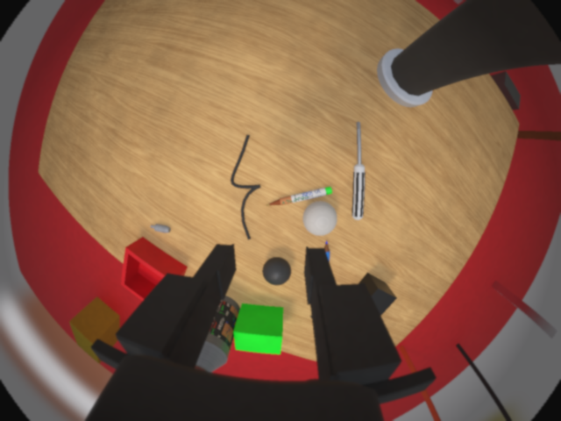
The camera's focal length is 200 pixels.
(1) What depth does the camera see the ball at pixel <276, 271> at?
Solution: Roughly 25 centimetres.
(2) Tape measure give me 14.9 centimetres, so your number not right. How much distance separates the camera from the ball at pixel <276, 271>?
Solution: 14.9 centimetres.
